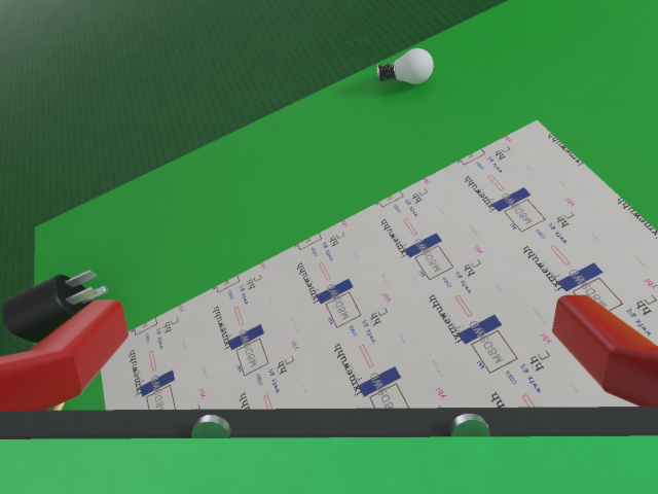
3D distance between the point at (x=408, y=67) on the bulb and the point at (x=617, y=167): 13.8 cm.
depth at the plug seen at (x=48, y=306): 25.7 cm.
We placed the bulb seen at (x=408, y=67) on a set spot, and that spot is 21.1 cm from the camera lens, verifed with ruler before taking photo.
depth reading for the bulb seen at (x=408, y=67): 21.1 cm.
